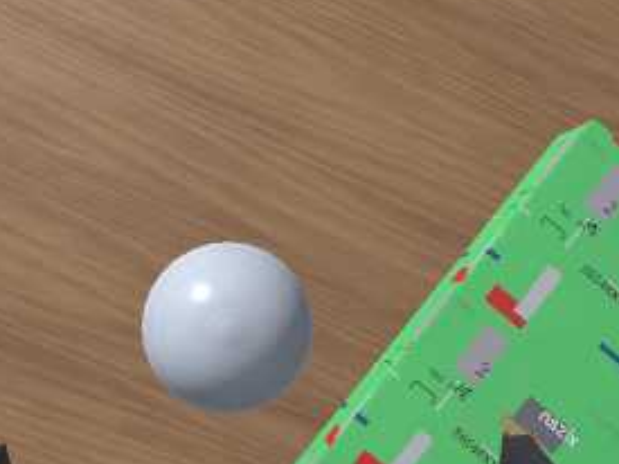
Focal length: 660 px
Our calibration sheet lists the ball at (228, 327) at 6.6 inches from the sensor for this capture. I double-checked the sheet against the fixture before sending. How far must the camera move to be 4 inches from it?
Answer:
2.6 inches
